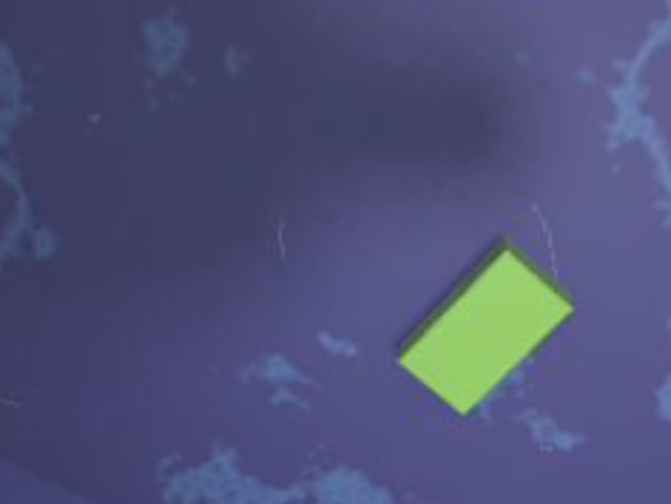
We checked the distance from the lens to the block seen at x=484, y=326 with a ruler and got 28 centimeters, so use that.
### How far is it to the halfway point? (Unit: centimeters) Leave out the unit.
14

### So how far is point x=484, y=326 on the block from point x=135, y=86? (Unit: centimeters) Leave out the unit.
13.1

